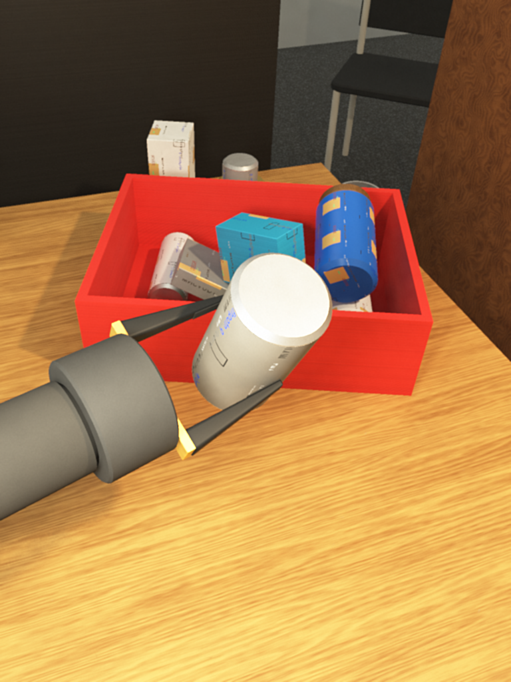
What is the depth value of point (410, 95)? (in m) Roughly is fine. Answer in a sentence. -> I'd estimate 2.37 m.
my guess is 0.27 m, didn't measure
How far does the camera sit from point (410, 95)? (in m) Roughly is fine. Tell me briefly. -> Around 2.37 m.
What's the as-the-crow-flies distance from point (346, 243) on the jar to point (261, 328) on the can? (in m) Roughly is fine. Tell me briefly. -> About 0.42 m.
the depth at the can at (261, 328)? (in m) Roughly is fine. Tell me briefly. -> About 0.37 m from the camera.
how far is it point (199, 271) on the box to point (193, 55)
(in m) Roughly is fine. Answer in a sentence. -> My estimate is 0.69 m.
